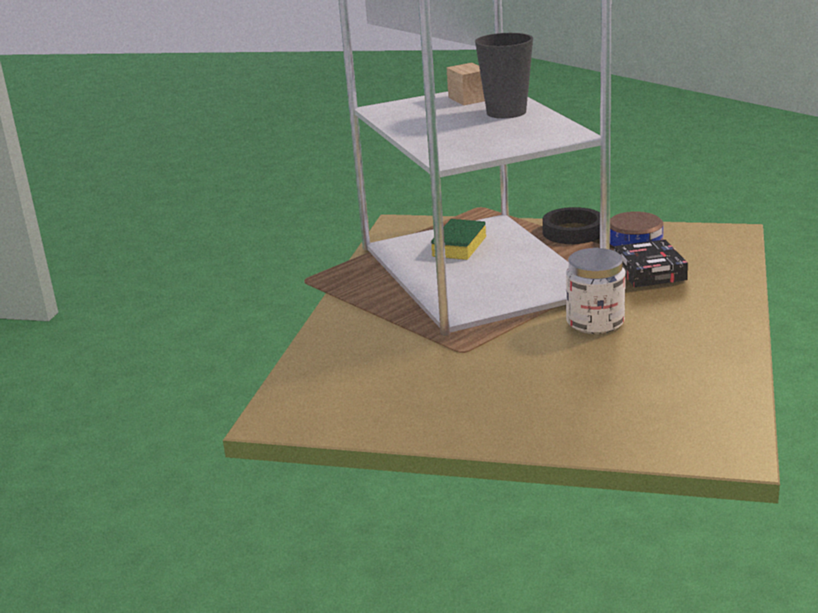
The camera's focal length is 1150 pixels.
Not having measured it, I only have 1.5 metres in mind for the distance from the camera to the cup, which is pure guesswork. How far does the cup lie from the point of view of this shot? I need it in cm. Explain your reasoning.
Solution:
Actual span ~ 12.6 cm
Endpoints: (504, 33), (504, 118)
Apparent span = 118 - 33 = 85 px
Distance = focal length * actual span / apparent span = 1150 * 12.6 / 85 = 170.5 cm
